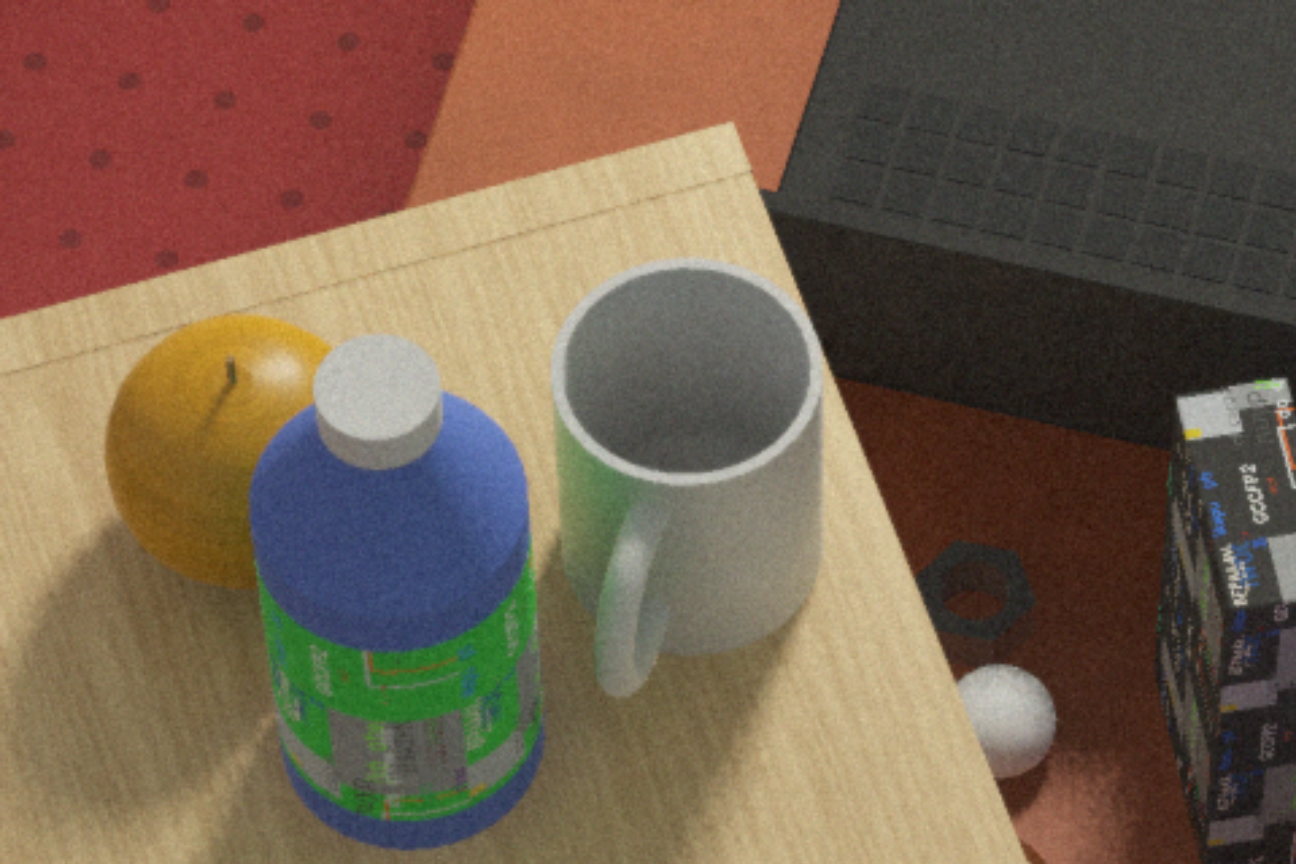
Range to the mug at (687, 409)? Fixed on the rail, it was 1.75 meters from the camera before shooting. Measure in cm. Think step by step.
Depth = 175.0 cm (as stated)
So the depth is 175.0 cm.
